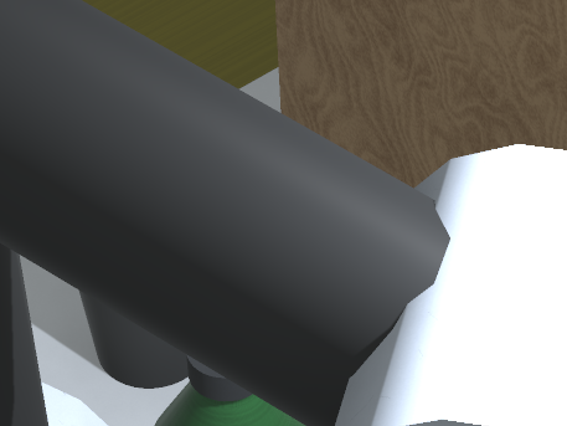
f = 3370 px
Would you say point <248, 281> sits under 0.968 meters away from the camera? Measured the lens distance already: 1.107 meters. no
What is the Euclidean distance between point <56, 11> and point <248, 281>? 0.123 meters
